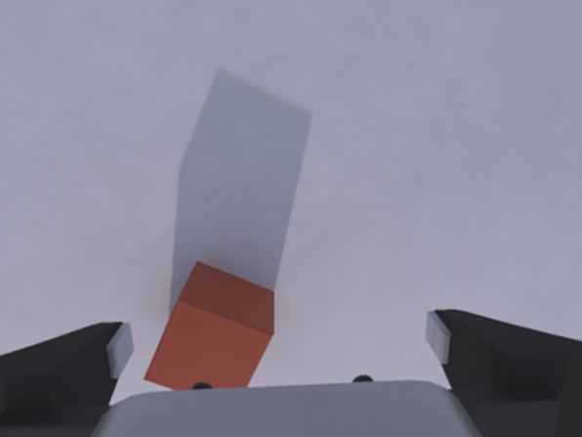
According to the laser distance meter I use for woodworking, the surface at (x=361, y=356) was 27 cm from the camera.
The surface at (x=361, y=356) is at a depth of 27 cm.
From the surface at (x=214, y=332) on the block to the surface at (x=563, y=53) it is 24.3 cm.
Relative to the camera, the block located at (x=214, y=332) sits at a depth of 20.4 cm.
